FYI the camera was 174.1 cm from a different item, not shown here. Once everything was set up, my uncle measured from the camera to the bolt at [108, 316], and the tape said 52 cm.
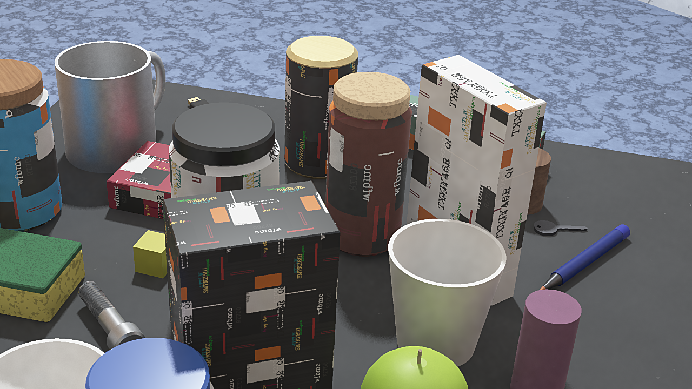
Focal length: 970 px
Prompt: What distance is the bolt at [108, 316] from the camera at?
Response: 52 cm.

